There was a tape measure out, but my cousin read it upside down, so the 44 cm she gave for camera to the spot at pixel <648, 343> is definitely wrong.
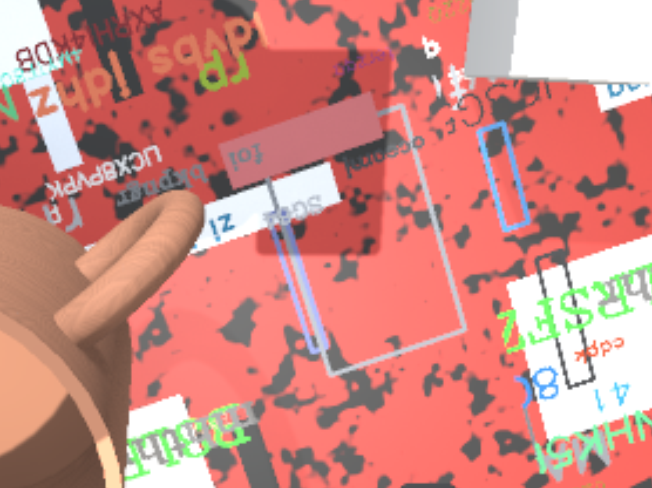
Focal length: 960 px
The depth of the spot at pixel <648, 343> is 31.2 cm.
